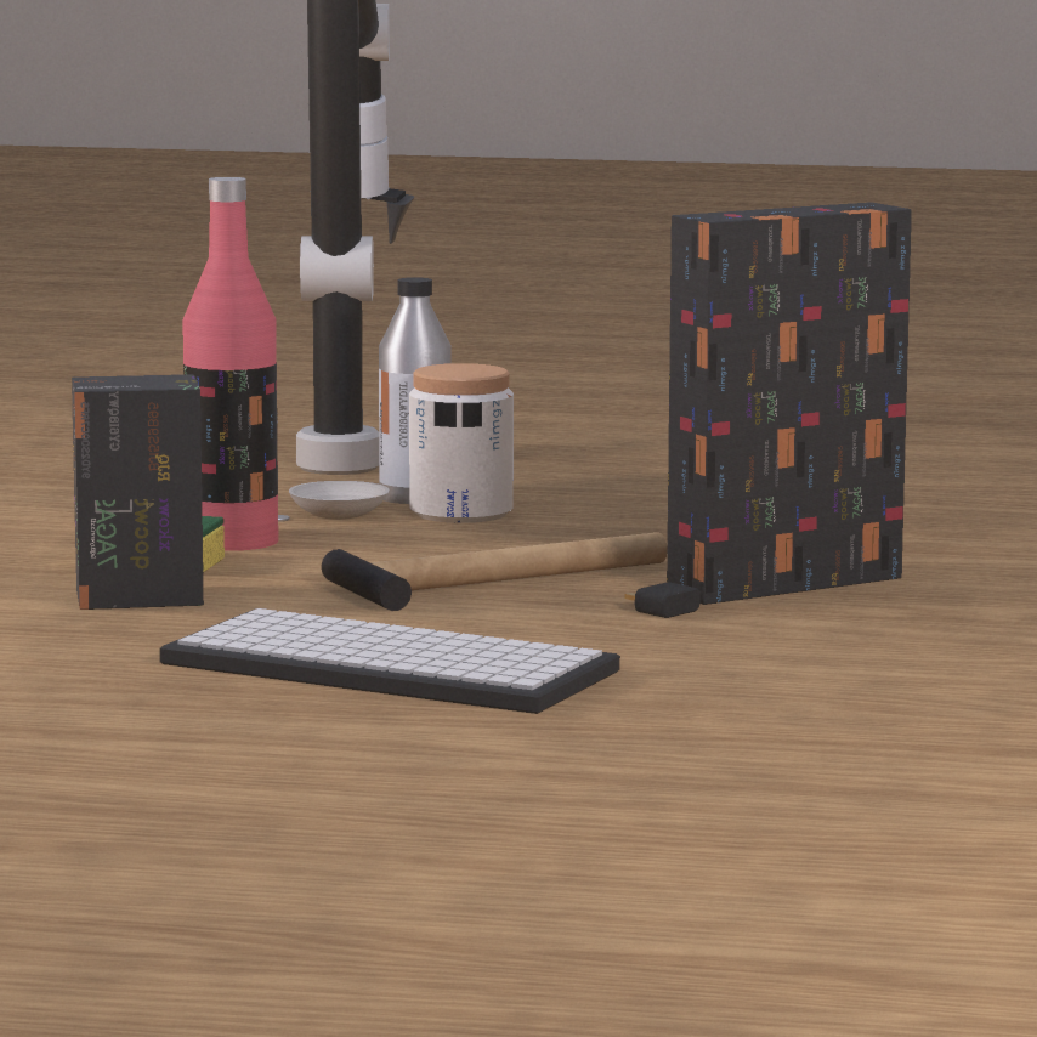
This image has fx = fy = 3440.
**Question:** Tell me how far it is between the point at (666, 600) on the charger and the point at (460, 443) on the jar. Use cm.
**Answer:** 38

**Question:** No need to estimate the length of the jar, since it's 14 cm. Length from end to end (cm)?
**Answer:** 14

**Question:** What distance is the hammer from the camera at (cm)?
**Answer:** 278

